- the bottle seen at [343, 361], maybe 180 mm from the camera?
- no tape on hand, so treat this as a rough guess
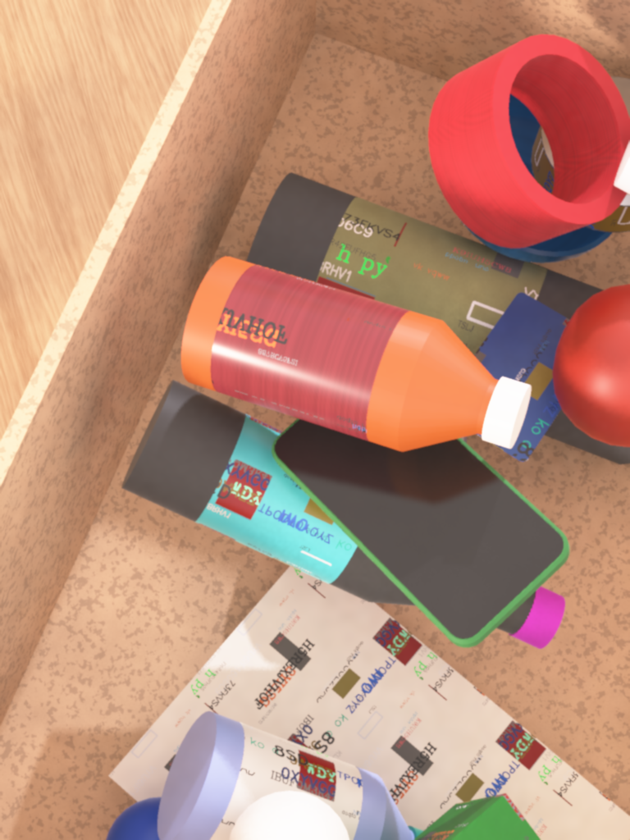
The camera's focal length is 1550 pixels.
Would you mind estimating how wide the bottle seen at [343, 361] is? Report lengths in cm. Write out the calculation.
Depth ≈ 70.5 cm
Edge pixels: (336, 429), (377, 301)
Apparent size = sqrt((377 - 336)^2 + (429 - 301)^2) = 134 px
Actual size = depth * apparent size / focal length = 70.5 * 134 / 1550 = 6.1 cm
